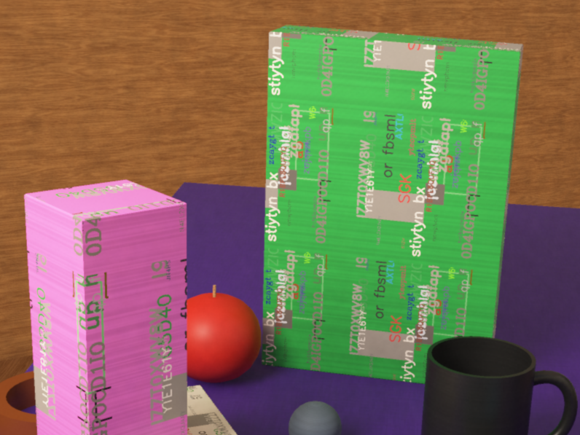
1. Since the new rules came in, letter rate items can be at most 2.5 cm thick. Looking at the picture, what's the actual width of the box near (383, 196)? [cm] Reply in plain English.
20.2 cm
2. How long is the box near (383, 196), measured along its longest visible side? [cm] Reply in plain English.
My estimate is 29.2 cm.
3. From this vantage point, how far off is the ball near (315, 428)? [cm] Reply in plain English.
The camera is 83.3 cm from the ball near (315, 428).
